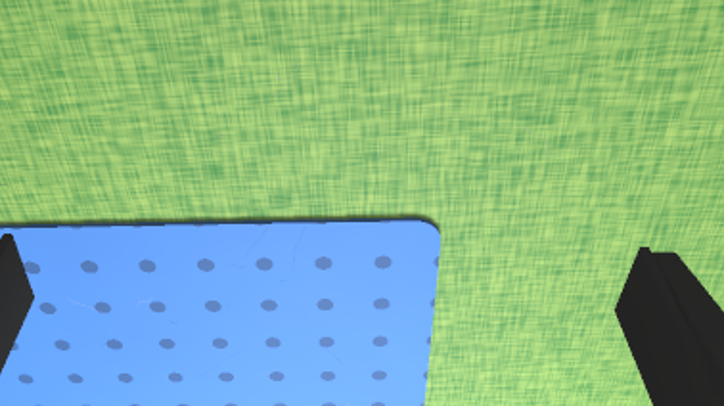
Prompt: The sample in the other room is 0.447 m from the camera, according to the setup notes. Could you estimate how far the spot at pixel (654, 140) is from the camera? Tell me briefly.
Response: 0.257 m.

